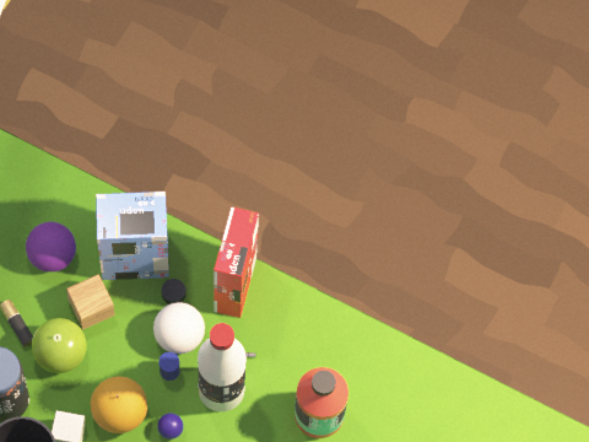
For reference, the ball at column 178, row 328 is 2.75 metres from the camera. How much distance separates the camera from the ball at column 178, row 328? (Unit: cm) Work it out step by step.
Distance from the camera ~ 275.0 cm (as stated)
So the depth is 275.0 cm.
